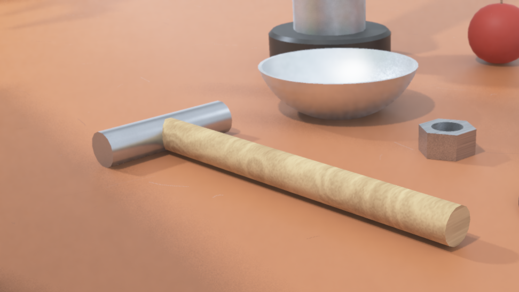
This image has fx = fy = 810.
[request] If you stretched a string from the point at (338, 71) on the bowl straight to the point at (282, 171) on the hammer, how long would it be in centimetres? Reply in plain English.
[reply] Between the point at (338, 71) on the bowl and the point at (282, 171) on the hammer, the distance is 26.7 cm.
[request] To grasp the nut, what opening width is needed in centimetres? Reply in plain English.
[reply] The width across the nut works out to 4.2 cm.
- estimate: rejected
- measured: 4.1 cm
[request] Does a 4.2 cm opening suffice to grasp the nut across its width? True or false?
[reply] true
